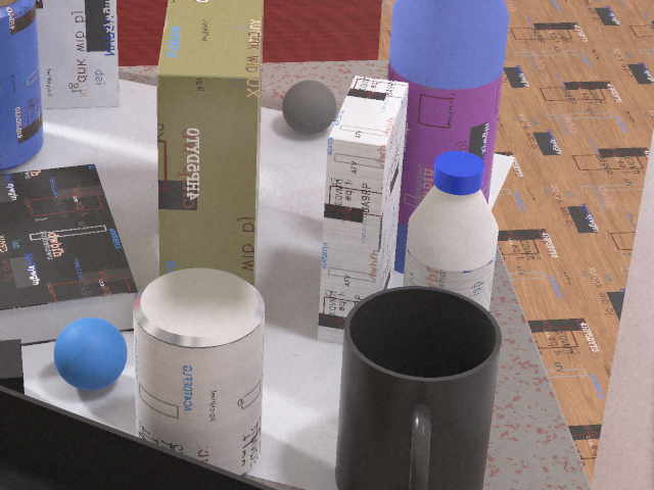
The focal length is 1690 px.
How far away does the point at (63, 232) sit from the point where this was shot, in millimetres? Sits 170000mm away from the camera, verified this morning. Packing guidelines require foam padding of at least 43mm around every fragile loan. About 1141mm, going by the photo. Is 170000mm a typo?
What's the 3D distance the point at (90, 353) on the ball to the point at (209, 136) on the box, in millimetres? about 151mm
